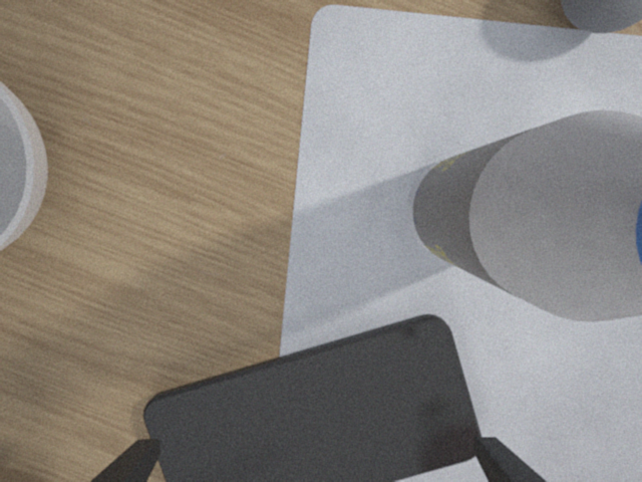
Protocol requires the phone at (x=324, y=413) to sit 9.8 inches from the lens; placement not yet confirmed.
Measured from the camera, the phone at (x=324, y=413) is 8.2 inches away.
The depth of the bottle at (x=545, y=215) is 3.4 inches.
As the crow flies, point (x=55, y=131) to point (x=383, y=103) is 6.2 inches.
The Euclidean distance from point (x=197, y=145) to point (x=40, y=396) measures 6 inches.
